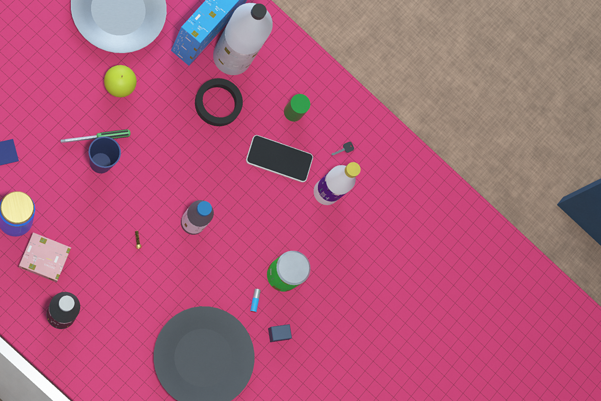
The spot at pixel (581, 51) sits 4.1m from the camera.
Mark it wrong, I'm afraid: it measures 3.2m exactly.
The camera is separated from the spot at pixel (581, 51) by 3.2m.
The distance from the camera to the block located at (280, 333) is 2.3m.
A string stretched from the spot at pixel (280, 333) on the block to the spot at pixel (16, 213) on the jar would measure 0.5m.
